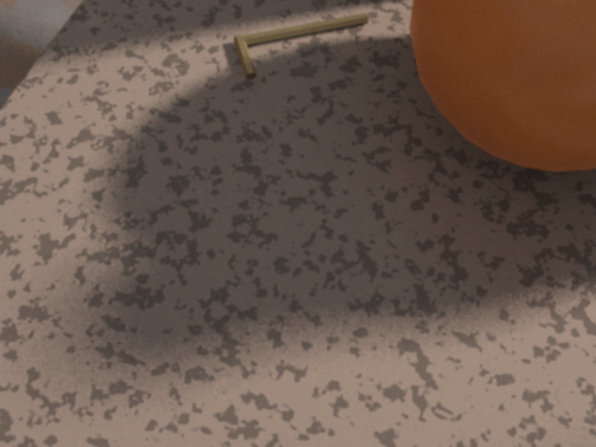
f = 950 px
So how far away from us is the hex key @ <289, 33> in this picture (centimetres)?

27cm

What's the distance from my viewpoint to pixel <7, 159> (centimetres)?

24.8cm

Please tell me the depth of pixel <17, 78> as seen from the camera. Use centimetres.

121cm

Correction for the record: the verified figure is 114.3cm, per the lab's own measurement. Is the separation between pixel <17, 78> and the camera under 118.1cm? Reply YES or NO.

YES

